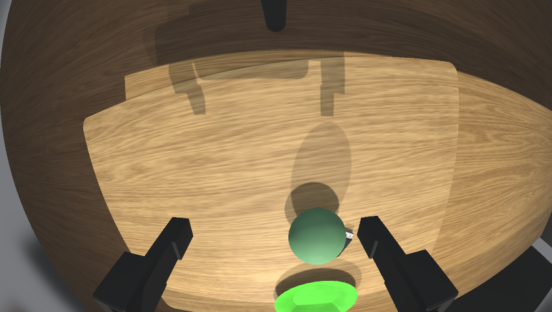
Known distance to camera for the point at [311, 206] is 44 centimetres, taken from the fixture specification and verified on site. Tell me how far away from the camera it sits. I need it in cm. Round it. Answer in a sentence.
In camera coordinates, the point at [311, 206] has a depth of 44 centimetres.
